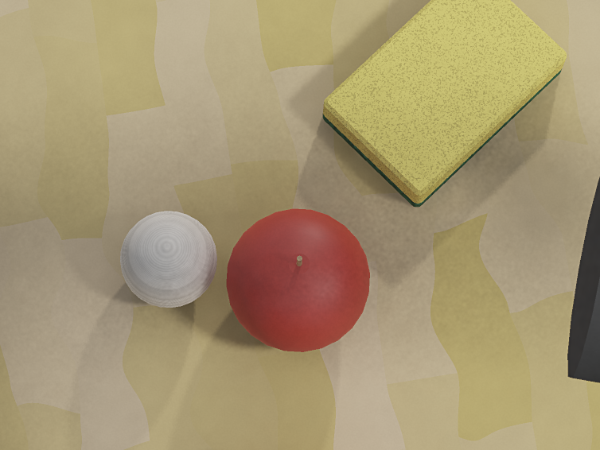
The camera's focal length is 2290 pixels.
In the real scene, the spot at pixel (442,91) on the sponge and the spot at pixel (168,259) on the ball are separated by 0.165 m, point to point.
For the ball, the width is 0.047 m.
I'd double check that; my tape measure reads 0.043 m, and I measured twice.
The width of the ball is 0.043 m.
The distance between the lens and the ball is 1.011 m.
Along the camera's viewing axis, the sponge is 1.05 m out.
